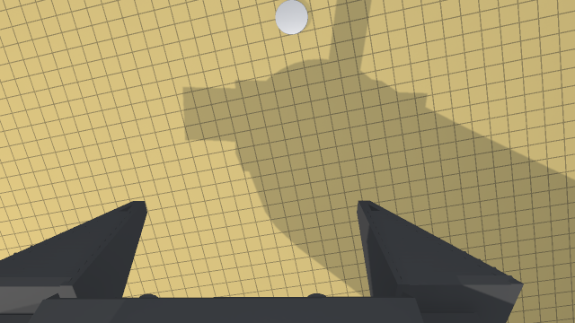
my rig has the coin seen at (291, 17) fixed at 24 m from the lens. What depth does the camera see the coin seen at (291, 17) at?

It looks closer to 24 cm, so I'd double-check that 24 m.

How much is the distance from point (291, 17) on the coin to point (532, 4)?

About 14 cm.

